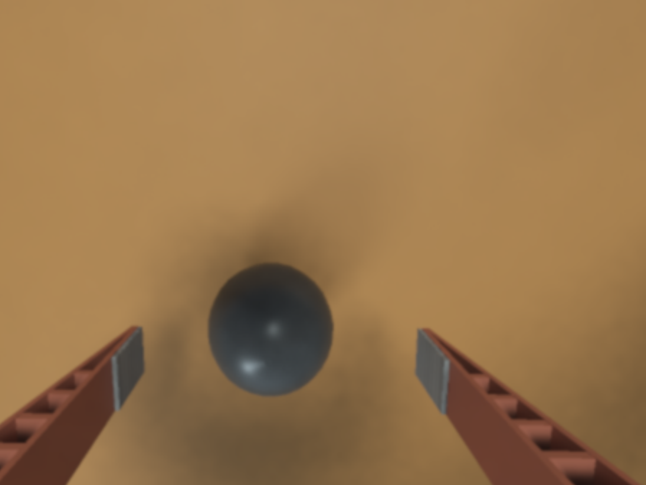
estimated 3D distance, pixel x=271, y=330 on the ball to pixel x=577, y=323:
172mm
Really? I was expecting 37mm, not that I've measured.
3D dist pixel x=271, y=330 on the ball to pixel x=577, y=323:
172mm
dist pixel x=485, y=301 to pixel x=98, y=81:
231mm
